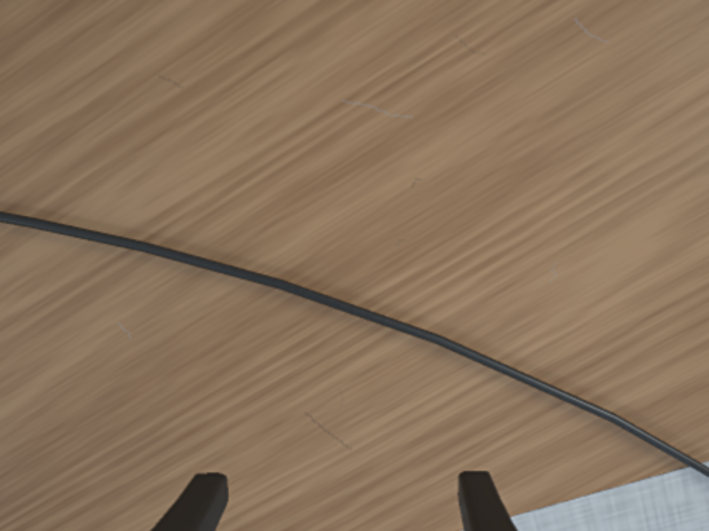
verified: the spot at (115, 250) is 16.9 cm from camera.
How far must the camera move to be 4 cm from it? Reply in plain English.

That would be 12.9 cm.

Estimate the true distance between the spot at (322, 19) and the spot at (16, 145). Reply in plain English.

8.8 cm

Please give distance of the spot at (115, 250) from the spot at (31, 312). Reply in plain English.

Straight line: 3.2 cm.

